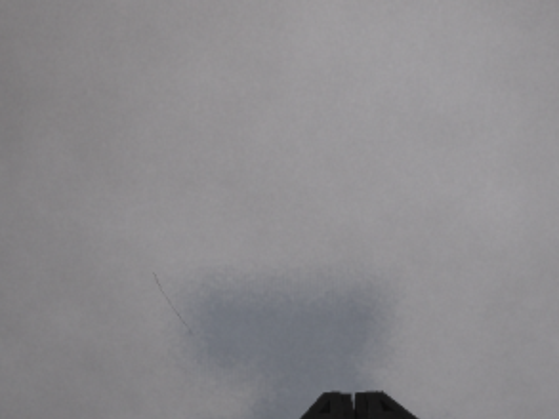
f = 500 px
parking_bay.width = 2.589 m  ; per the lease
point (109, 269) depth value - 0.168 m.
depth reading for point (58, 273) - 0.17 m.
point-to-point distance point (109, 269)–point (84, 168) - 0.037 m.
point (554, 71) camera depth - 0.133 m.
